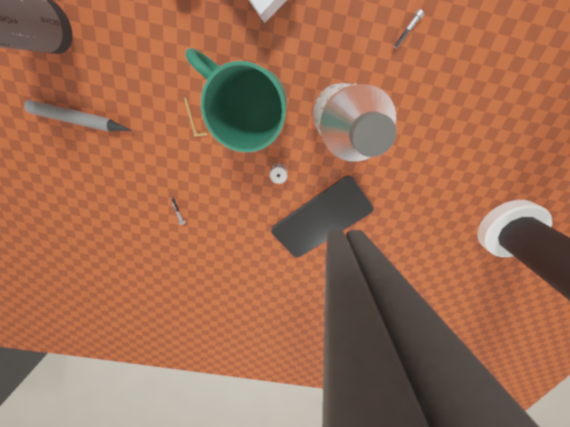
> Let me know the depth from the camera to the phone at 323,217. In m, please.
0.379
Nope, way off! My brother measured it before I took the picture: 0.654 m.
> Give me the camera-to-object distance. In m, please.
0.654
